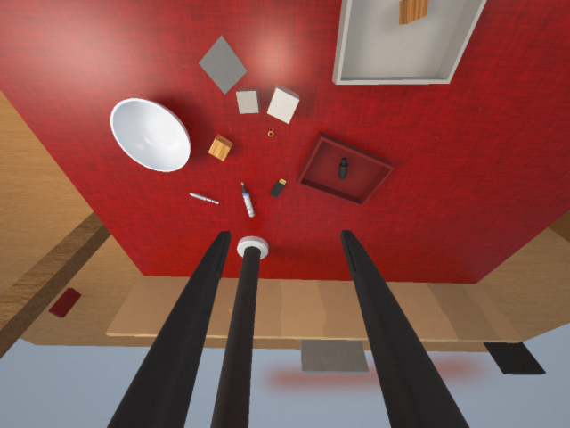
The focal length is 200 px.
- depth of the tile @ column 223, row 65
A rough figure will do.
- It's roughly 31 cm from the lens.
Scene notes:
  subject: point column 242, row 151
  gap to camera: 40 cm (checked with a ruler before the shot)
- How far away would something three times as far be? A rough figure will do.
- That comes to 120 cm.
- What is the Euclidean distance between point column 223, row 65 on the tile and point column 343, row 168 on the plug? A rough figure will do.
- I get 27 cm.
